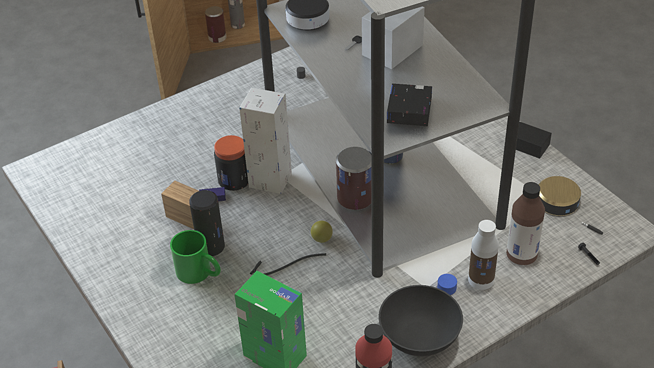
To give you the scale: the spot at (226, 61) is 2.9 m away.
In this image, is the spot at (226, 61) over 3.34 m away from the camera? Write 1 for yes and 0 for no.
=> 0
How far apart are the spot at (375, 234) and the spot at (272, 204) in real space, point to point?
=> 0.25 m
